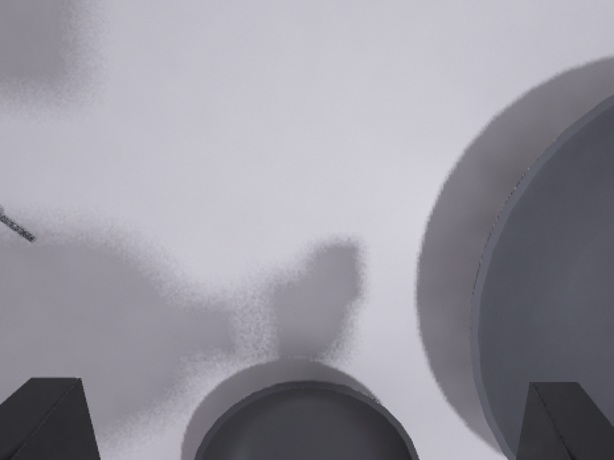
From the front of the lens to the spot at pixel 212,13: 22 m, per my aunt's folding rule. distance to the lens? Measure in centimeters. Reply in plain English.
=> It looks closer to 22.3 cm, so I'd double-check that 22 m.
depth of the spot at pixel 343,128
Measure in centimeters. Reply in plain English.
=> That's 22.5 cm.
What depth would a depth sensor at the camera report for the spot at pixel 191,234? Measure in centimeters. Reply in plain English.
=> About 23.4 cm.
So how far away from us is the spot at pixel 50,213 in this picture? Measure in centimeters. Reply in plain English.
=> The depth is 23.7 cm.
